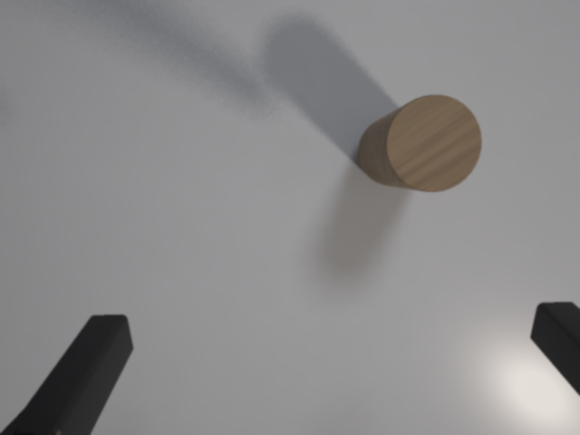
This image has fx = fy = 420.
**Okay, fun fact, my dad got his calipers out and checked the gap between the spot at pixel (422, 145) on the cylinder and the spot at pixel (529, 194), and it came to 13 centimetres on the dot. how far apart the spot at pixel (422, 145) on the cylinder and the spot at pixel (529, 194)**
13 centimetres

